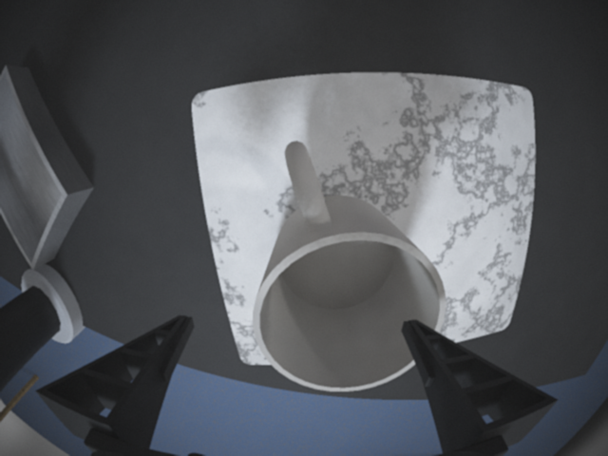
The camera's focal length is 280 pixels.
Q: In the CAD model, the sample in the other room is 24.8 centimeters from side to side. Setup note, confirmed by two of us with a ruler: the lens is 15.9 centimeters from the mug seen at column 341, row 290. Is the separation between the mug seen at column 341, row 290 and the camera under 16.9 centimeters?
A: Yes
